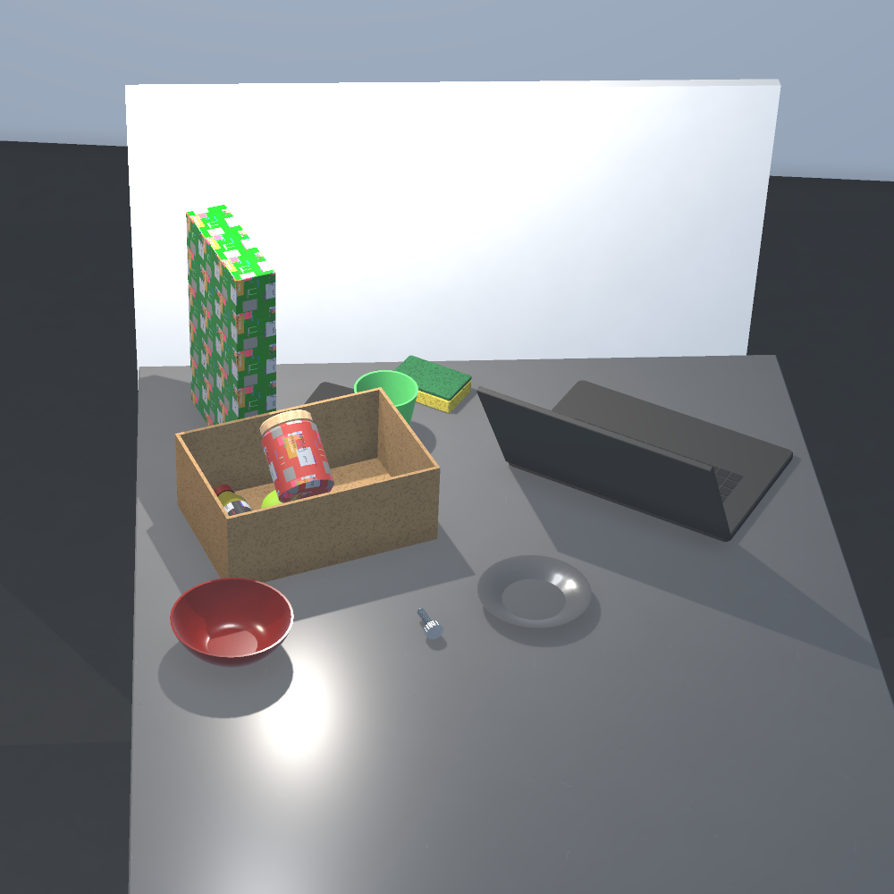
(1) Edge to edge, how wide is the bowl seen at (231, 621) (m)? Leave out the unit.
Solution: 0.15
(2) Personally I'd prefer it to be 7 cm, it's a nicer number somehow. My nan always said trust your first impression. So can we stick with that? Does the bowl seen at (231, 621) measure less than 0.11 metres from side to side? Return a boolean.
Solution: False
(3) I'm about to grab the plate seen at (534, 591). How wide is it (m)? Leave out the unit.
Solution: 0.15
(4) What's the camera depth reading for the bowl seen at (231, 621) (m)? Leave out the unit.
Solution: 3.27
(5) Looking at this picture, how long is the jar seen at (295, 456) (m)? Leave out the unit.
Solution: 0.12
